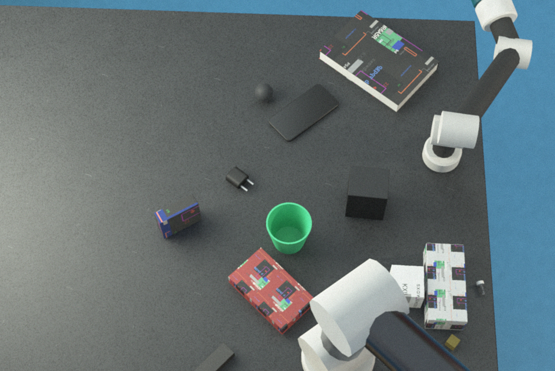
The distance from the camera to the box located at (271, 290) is 169 cm.
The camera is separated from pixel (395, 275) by 168 cm.
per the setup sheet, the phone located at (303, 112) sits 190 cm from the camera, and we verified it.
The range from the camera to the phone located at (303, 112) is 190 cm.
